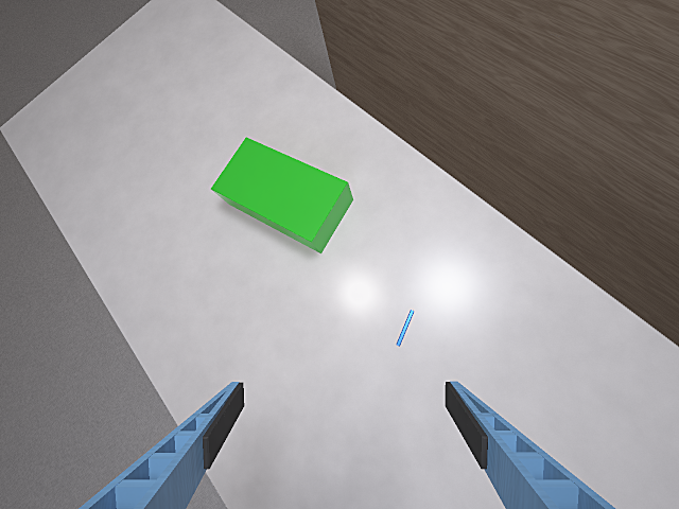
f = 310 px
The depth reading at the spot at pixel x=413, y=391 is 0.377 meters.
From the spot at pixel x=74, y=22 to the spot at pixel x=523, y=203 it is 2.782 meters.
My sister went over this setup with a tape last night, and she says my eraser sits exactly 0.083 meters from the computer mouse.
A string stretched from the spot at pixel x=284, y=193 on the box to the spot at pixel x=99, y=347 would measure 1.381 meters.
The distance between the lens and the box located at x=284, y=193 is 0.421 meters.
